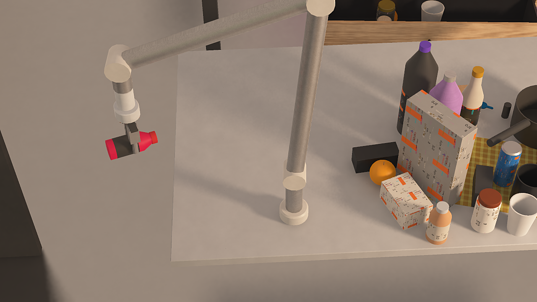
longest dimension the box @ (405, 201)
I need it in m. 0.14
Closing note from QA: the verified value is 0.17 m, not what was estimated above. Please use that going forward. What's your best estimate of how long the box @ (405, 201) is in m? 0.17
